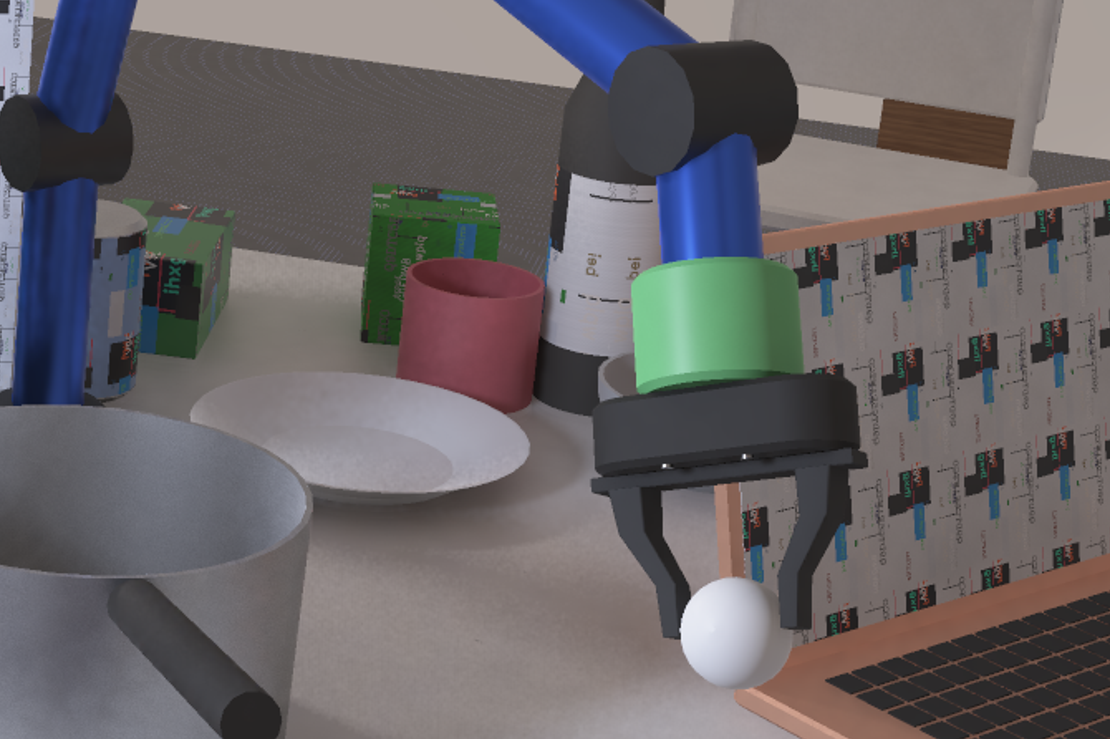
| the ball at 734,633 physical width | 3.9 cm |
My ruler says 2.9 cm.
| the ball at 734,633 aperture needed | 2.9 cm |
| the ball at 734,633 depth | 73.7 cm |
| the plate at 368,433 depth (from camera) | 115.6 cm |
